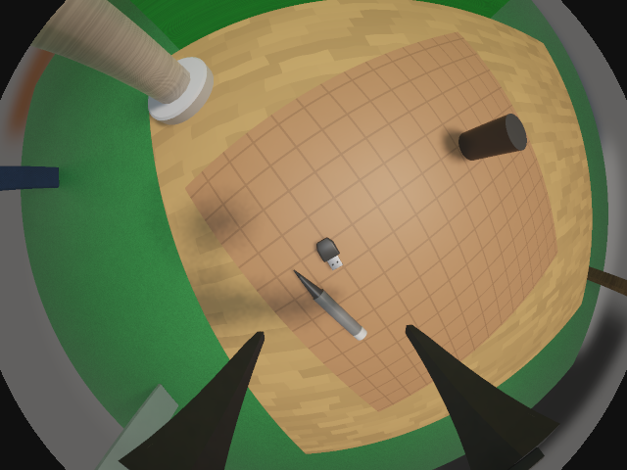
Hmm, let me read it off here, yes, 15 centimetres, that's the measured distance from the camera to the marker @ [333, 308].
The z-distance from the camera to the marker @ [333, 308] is 15 centimetres.
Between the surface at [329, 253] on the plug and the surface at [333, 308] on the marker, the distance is 4 centimetres.
